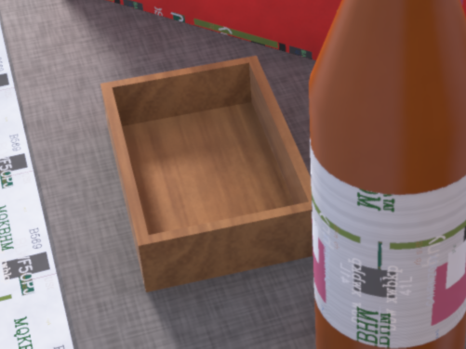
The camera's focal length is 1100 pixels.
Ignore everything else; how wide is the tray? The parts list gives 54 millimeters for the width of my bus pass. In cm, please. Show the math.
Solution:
Distance ≈ 50.4 cm
Edges: (122, 188), (298, 150)
Size in the image = √((298 - 122)² + (188 - 150)²) = 180 px
Physical size = distance × size in the image / focal length = 50.4 × 180 / 1100 = 8.2 cm
